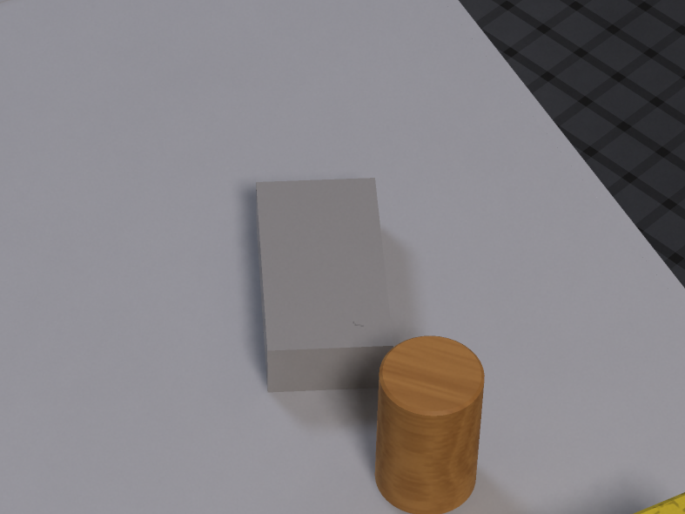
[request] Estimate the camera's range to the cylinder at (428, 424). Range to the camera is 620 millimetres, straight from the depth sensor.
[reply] 620 millimetres
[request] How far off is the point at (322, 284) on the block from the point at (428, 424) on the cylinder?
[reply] approximately 67 millimetres
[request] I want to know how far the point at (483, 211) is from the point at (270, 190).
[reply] approximately 58 millimetres
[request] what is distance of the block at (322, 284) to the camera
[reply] approximately 674 millimetres
